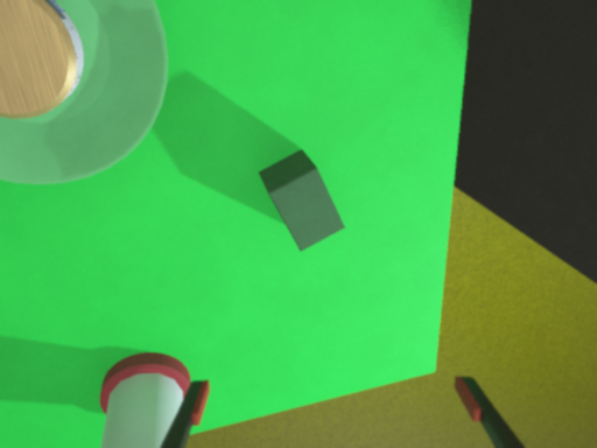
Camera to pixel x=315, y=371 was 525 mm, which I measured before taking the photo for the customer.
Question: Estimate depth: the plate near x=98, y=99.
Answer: 335 mm

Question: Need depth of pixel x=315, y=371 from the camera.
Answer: 525 mm

